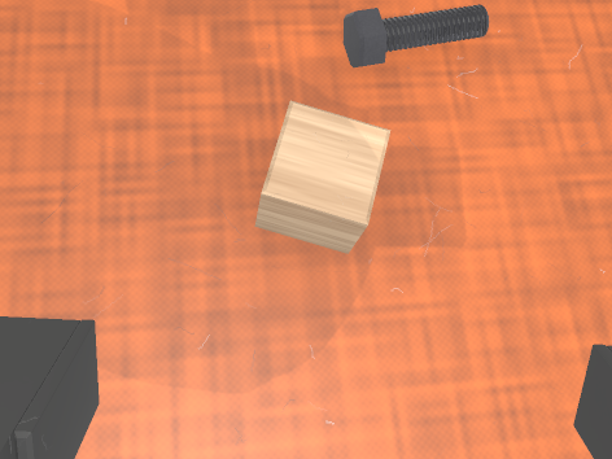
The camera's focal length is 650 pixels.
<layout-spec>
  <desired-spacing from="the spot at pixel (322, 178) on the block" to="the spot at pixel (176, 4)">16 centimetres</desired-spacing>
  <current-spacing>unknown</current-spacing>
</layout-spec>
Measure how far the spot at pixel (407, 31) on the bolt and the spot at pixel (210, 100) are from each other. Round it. About 7 centimetres
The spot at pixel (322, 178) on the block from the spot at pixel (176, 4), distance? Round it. About 10 centimetres
